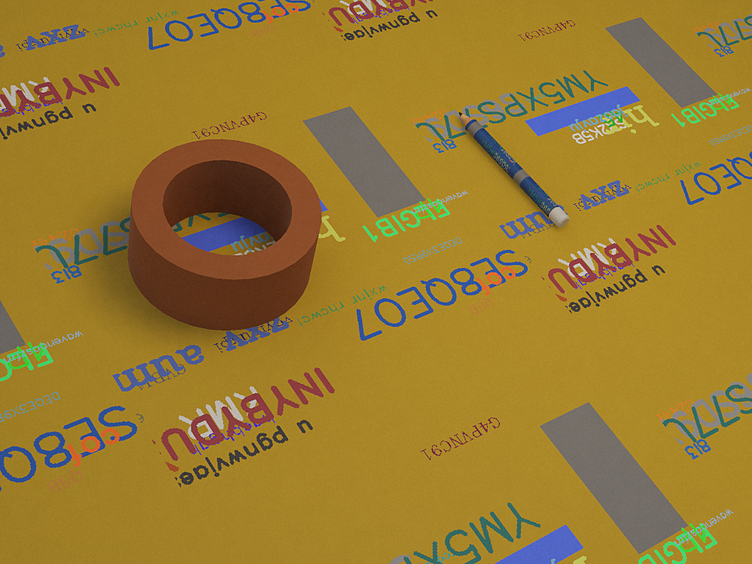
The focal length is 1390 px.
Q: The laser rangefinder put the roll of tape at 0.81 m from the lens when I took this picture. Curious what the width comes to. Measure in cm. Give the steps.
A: Depth ~ 81.0 cm (as stated)
Edges: (130, 215), (314, 254)
Apparent size = sqrt((314 - 130)**2 + (254 - 215)**2) = 188 px
Actual size = depth * apparent size / focal length = 81.0 * 188 / 1390 = 11.0 cm
